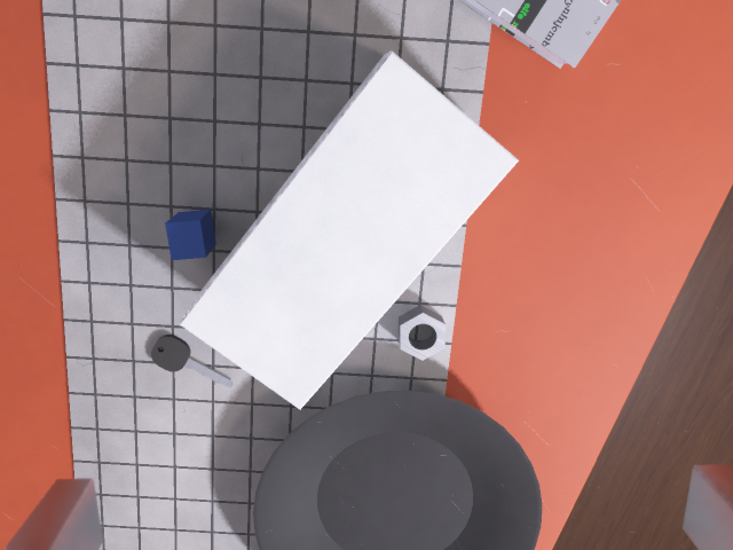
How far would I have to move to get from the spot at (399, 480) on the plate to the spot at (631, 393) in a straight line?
About 1005 millimetres, straight-line.
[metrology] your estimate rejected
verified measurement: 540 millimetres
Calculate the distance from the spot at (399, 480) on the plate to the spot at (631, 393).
Straight line: 540 millimetres.
